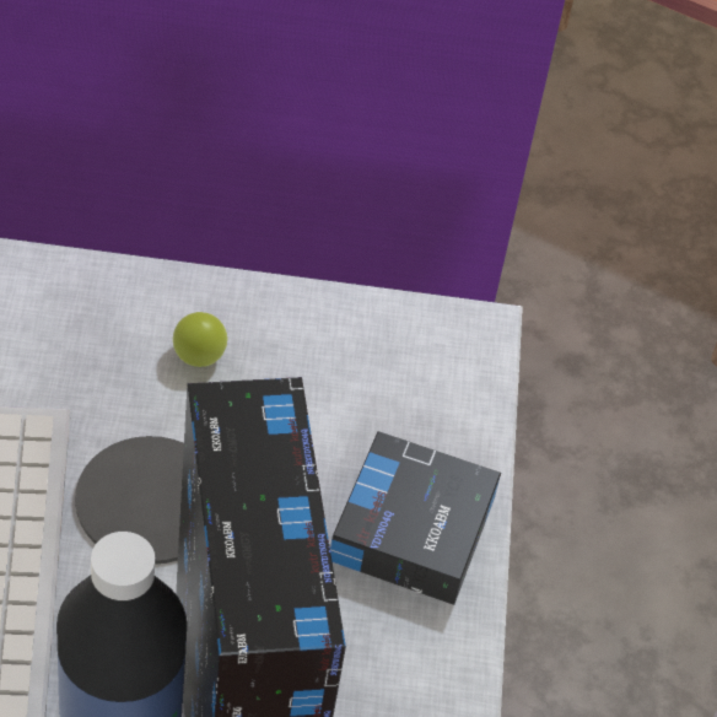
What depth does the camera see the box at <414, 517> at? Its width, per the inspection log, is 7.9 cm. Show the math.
Actual size = 7.9 cm (from the question)
Opposite edges: (349, 493), (478, 539)
Size in pixels = √((478 - 349)² + (539 - 493)²) = 137 px
Focal length ≈ 2050 px
Depth = focal length · actual size / size in pixels = 2050 · 7.9 / 137 = 118.2 cm
